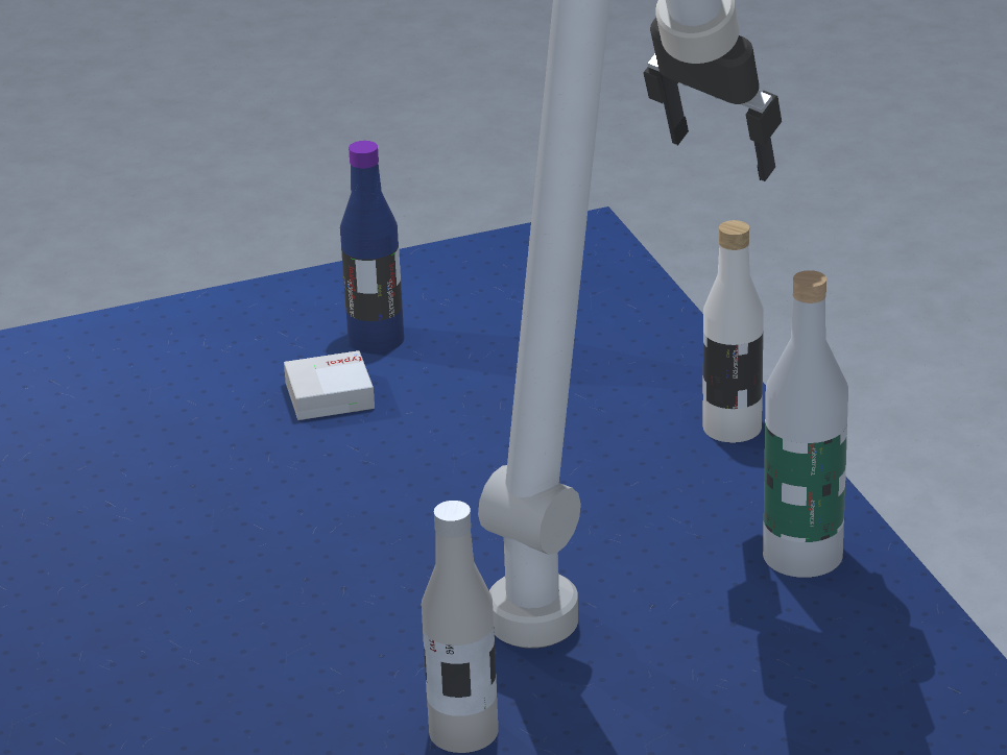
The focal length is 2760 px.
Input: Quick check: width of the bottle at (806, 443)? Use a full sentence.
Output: In reality, the bottle at (806, 443) is 0.07 meters wide.
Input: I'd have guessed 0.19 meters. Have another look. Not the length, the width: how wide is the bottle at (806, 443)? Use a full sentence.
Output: For the bottle at (806, 443), the width is 0.07 meters.
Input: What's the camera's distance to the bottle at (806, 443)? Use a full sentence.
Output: Measured from the camera, the bottle at (806, 443) is 2.52 meters away.
